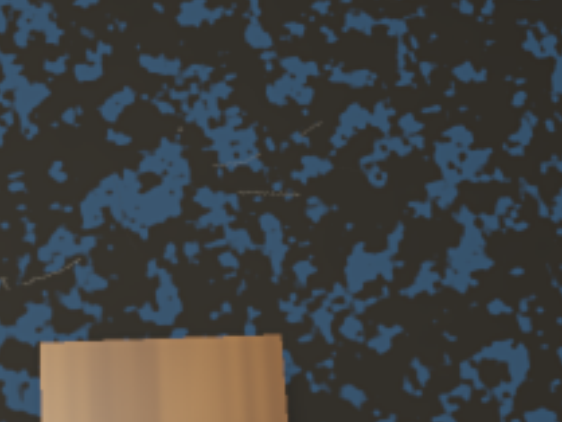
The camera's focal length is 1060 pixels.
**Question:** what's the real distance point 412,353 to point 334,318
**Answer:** They're about 0.014 m apart.

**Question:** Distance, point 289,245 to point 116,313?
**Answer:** Roughly 0.032 m.

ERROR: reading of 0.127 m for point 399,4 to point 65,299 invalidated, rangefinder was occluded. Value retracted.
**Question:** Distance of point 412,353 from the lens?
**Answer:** Depth: 0.185 m.

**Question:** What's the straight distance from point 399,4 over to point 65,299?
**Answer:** Looks like 0.083 m.

